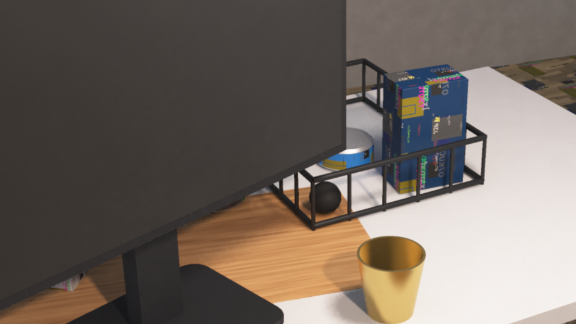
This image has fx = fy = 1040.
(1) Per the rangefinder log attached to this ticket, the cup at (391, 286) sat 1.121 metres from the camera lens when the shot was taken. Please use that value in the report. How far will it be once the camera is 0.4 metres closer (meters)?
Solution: Going by the figure you gave, it's 0.721 metres.
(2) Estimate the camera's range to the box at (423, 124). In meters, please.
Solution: Seen from the camera, the box at (423, 124) lies at a depth of 1.385 metres.
